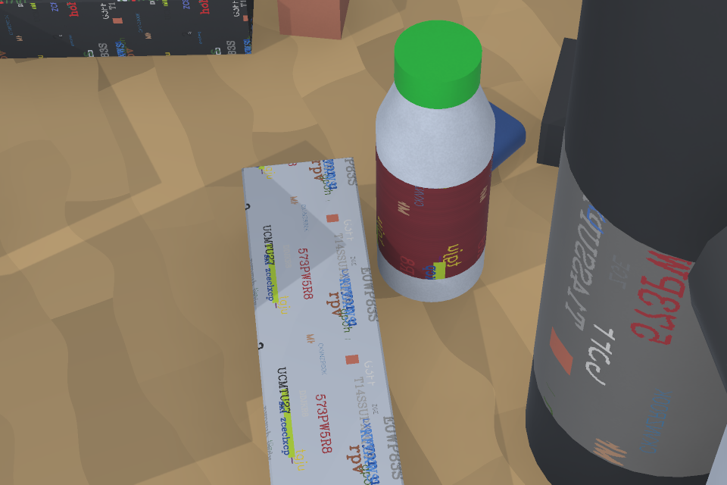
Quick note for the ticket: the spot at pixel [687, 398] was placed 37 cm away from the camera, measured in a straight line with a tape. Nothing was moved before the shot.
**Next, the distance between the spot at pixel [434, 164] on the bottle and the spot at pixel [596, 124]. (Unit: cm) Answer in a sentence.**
I get 10.8 cm.

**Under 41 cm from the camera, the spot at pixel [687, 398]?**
yes

